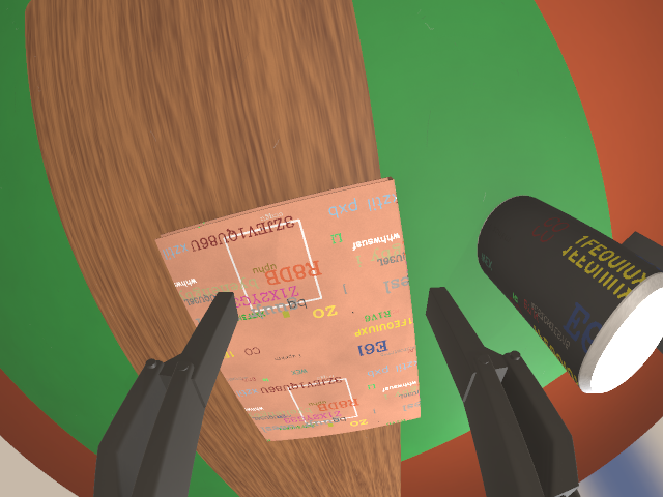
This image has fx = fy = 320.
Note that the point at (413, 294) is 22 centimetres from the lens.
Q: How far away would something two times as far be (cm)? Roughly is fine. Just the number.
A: 44
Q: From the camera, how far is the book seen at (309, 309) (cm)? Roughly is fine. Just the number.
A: 21
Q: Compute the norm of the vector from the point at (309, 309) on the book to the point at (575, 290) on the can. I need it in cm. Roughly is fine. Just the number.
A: 16
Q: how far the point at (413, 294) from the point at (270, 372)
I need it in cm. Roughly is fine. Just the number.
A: 13
